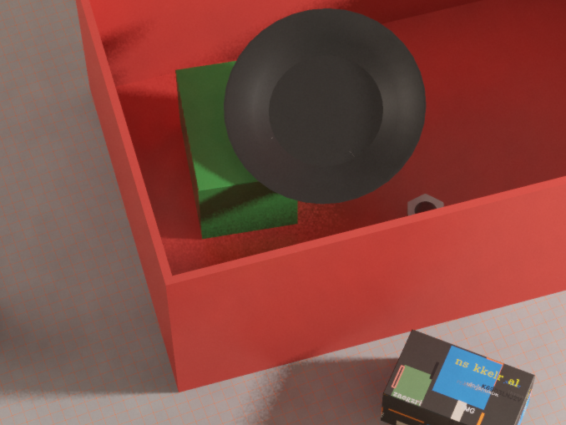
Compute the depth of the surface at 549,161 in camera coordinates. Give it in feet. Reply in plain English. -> It's roughly 6.8 feet from the lens.
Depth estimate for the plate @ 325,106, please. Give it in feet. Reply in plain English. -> Around 6.4 feet.
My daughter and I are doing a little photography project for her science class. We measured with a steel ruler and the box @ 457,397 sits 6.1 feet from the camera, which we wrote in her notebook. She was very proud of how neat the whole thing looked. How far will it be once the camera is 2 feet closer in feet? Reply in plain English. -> Going by the figure you gave, it's 4.1 feet.
